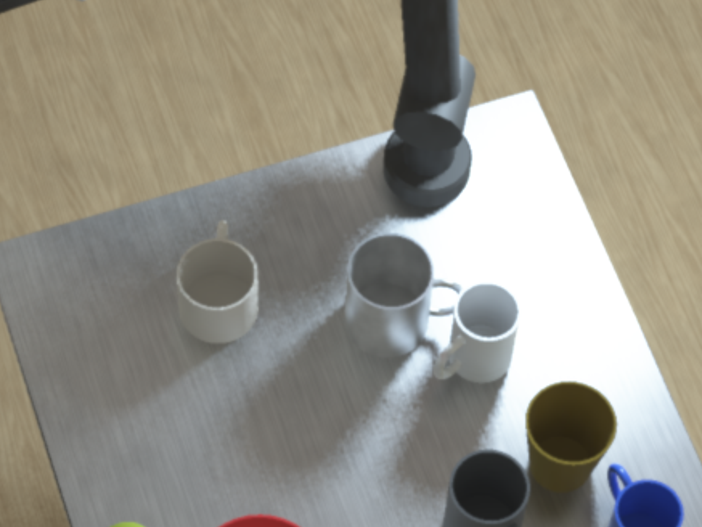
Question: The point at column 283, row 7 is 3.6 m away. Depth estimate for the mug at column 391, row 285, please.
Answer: About 2.56 m.

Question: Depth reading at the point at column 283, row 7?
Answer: 3.6 m.

